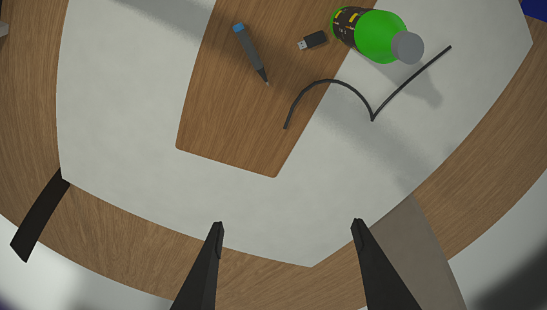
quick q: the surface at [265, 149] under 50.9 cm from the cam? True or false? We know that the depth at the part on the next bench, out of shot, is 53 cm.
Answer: true
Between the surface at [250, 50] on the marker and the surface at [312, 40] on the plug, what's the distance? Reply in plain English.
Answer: Straight line: 9.3 cm.
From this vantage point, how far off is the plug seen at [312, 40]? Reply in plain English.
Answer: About 30.9 cm from the camera.
